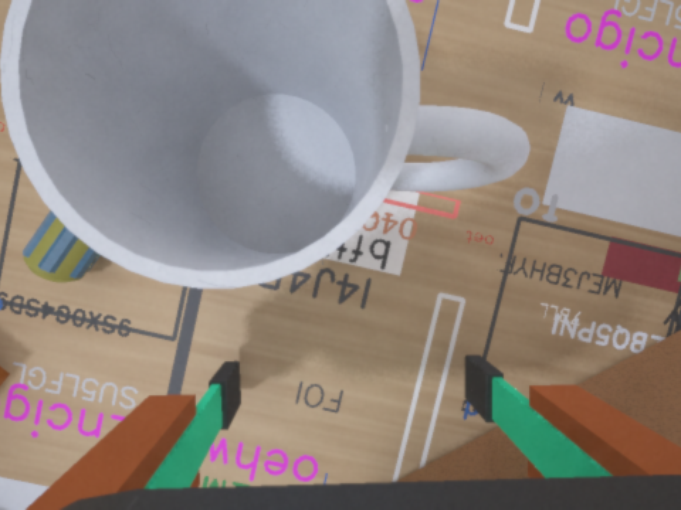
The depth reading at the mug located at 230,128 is 12.4 centimetres.
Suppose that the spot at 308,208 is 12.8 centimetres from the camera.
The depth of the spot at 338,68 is 9 centimetres.
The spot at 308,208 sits 12.8 centimetres from the camera.
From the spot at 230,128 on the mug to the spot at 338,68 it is 5.6 centimetres.
